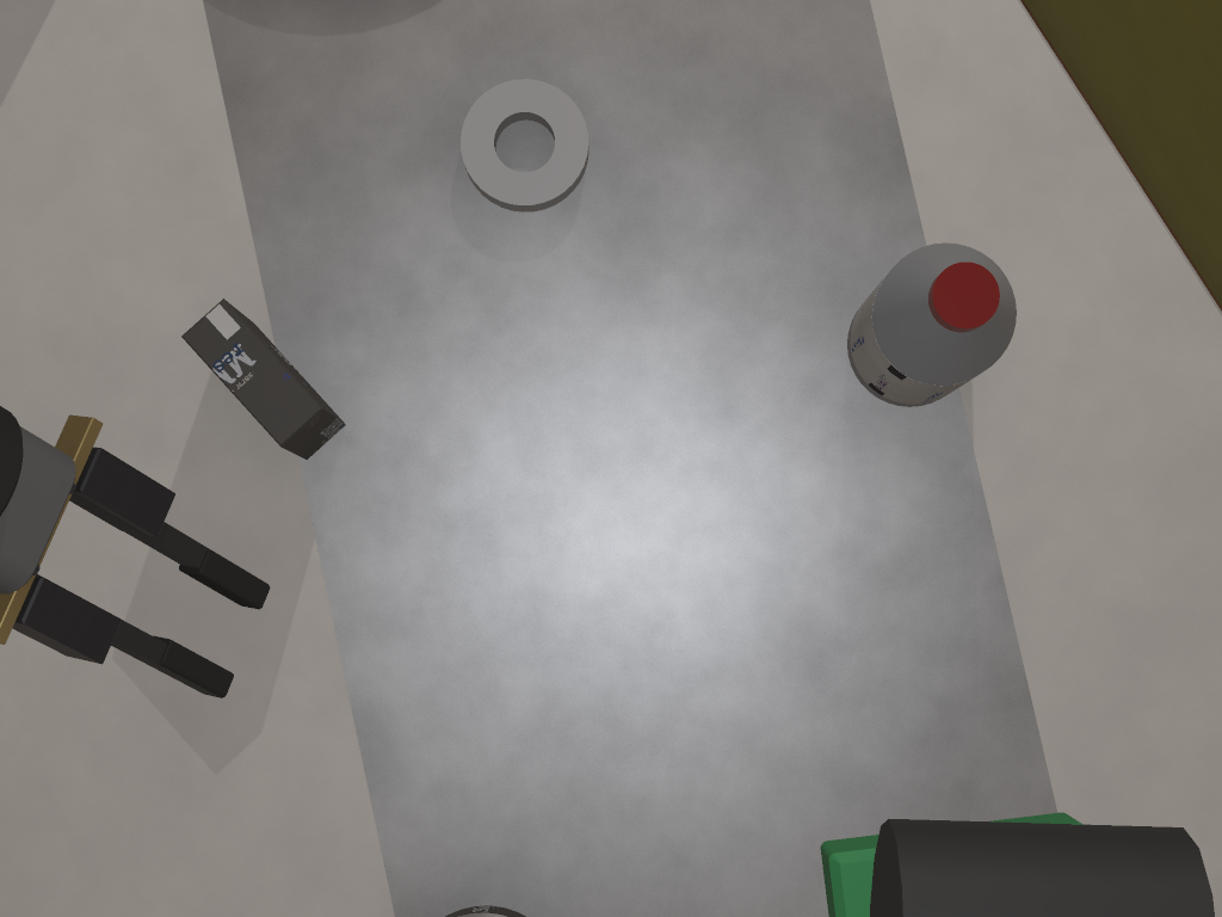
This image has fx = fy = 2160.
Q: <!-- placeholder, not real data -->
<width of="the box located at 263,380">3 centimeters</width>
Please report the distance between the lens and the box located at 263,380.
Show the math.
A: True size: about 3.1 cm
Endpoints: (240, 401), (286, 359)
Size in the image = sqrt((286 - 240)^2 + (401 - 359)^2) = 62 px
Distance from the camera = focal length * true size / size in the image = 2160 * 3.1 / 62 = 108.0 cm
